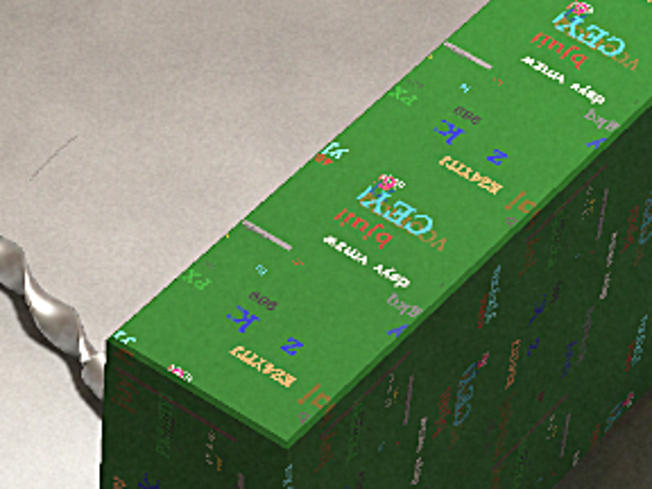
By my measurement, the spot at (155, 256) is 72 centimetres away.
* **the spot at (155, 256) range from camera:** 72 centimetres
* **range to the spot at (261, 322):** 59.7 centimetres
